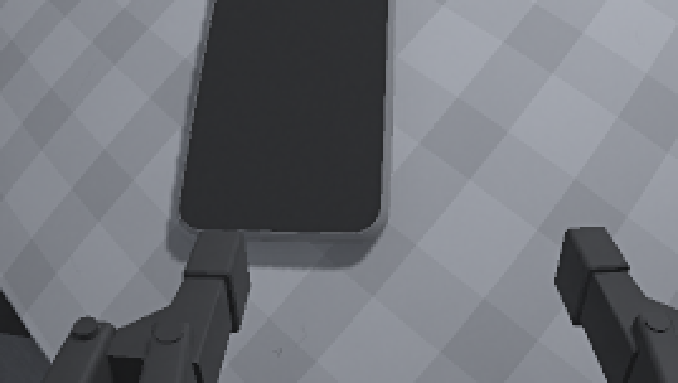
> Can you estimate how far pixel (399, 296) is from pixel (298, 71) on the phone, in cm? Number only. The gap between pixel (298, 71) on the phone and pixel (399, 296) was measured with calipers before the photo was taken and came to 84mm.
8.4
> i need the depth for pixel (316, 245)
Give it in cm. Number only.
19.1
